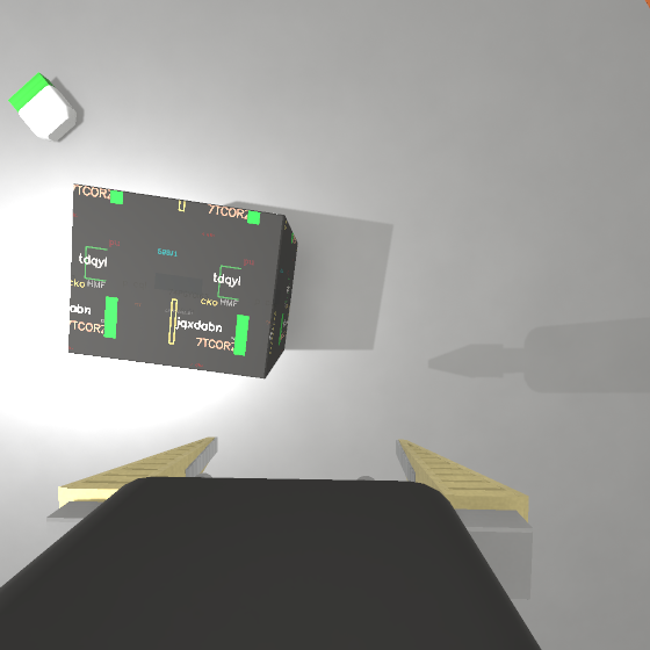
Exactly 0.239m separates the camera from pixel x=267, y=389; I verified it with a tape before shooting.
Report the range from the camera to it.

0.239m

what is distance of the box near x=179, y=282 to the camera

0.147m

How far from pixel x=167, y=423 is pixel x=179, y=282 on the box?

0.158m

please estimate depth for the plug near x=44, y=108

0.201m

